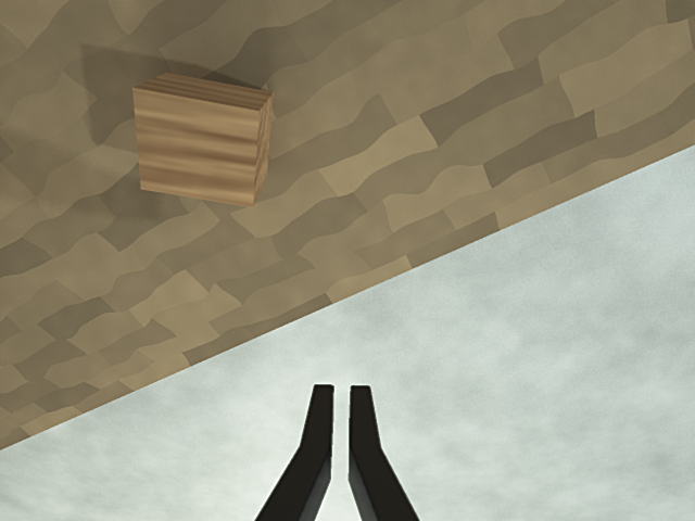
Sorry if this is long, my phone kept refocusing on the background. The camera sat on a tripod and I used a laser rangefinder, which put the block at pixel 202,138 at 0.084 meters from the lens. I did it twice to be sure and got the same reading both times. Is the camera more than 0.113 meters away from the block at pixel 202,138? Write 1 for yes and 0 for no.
0
